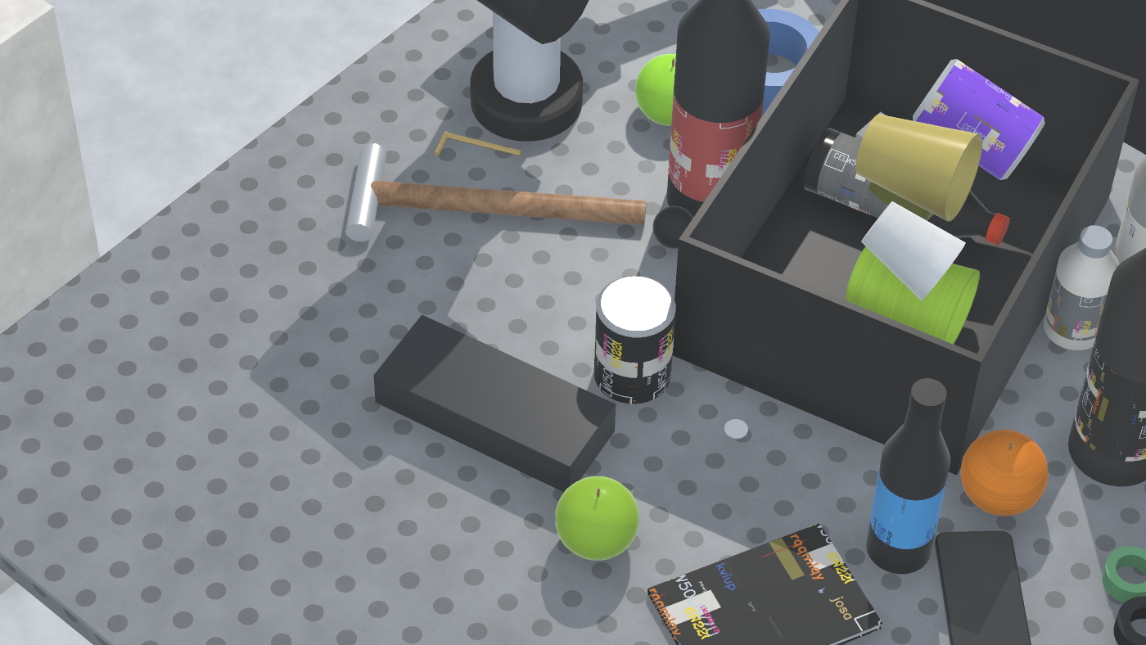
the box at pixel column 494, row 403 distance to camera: 2.49 metres
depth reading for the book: 2.4 metres
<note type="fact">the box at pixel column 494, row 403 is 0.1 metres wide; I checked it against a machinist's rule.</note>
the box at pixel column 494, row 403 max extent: 0.23 metres
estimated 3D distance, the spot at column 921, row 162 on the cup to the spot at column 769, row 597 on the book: 0.46 metres
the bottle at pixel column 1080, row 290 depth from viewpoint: 2.65 metres
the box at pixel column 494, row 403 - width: 0.1 metres
